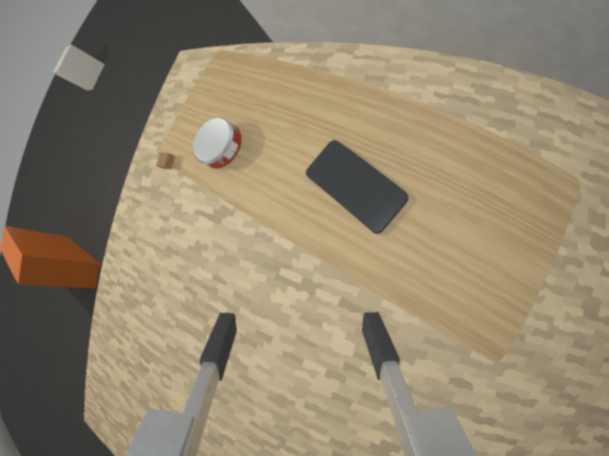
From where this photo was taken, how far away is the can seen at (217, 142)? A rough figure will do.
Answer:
48cm
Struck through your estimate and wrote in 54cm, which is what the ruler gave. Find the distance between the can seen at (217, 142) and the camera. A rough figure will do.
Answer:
54cm
